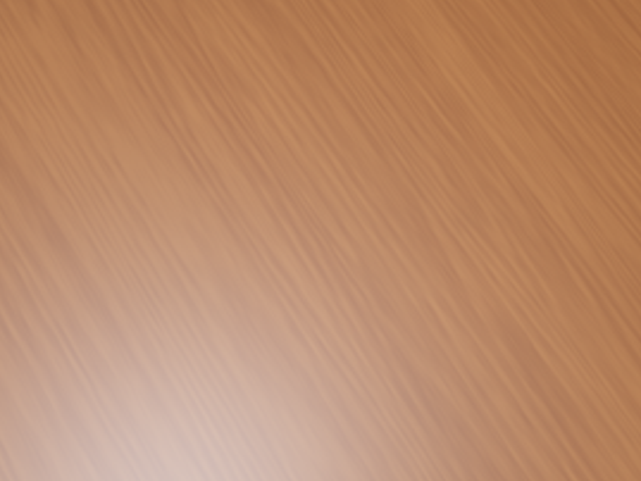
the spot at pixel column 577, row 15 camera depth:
14 inches
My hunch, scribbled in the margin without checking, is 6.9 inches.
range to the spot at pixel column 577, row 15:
14 inches
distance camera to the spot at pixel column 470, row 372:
9.8 inches
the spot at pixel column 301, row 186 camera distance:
10.6 inches
